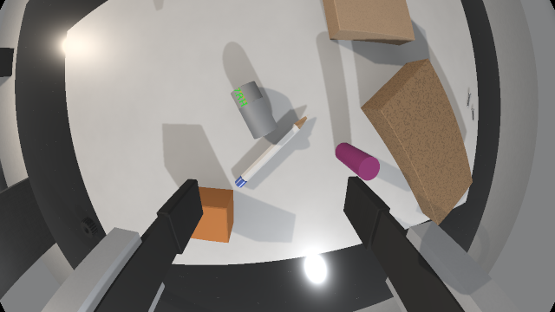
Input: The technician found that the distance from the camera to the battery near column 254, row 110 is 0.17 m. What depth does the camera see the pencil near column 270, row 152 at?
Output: The depth is 0.198 m.
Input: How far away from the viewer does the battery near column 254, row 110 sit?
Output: I'll go with the given 0.17 m.
